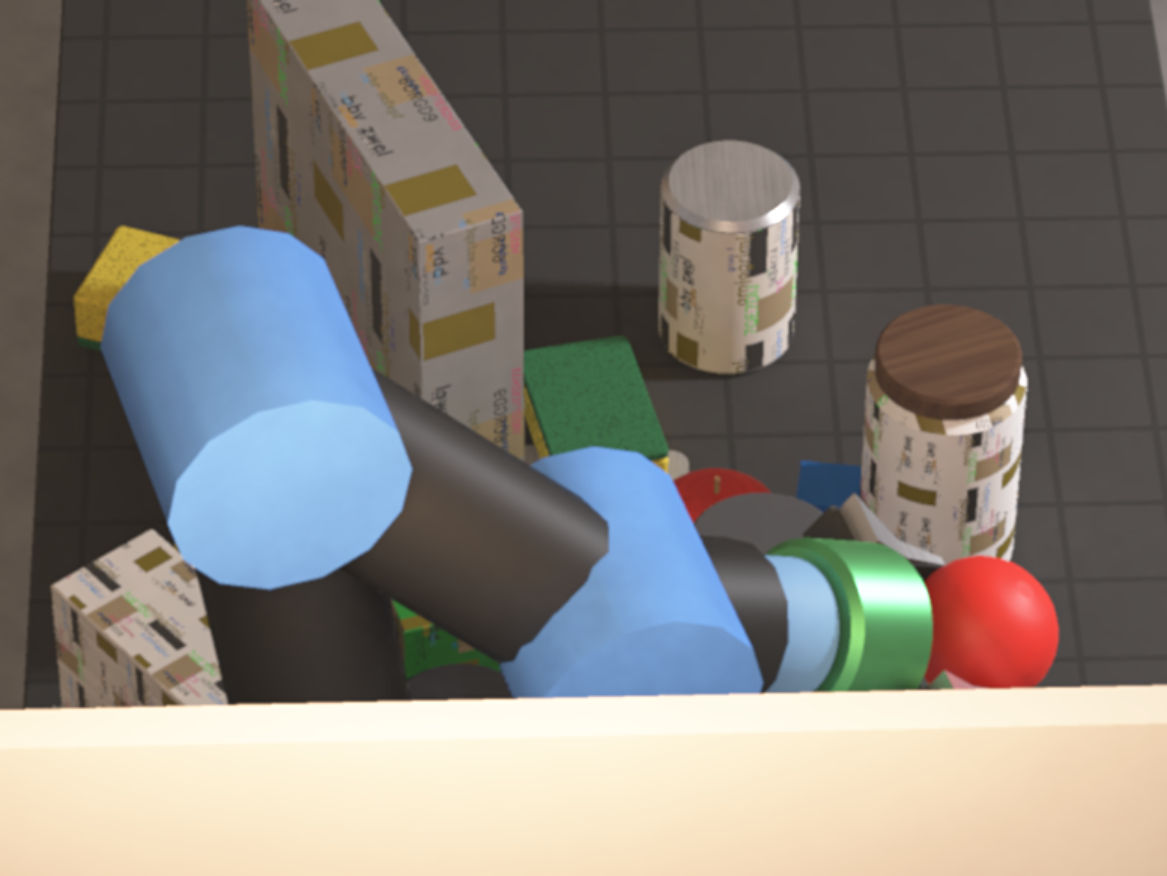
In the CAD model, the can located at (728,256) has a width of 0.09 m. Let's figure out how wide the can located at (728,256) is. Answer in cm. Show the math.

Real size ≈ 9.0 cm, as given
Answer: 9.0 cm
